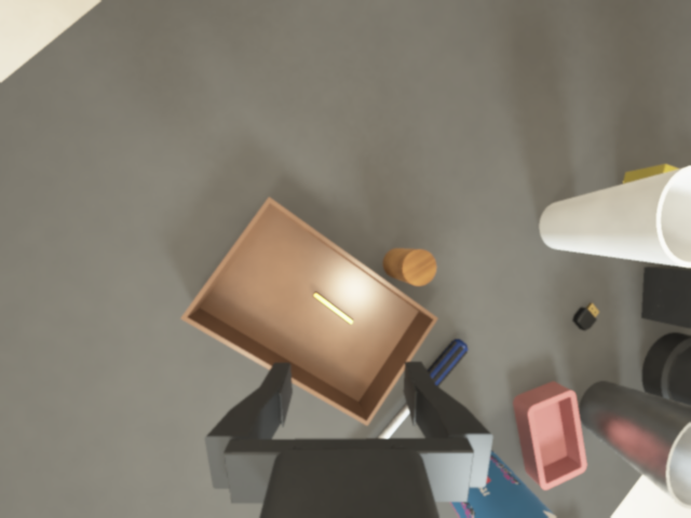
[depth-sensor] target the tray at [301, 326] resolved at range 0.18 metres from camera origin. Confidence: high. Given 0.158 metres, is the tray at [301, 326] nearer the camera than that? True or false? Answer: false
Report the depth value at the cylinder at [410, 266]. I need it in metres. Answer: The z-distance from the camera to the cylinder at [410, 266] is 0.157 metres.
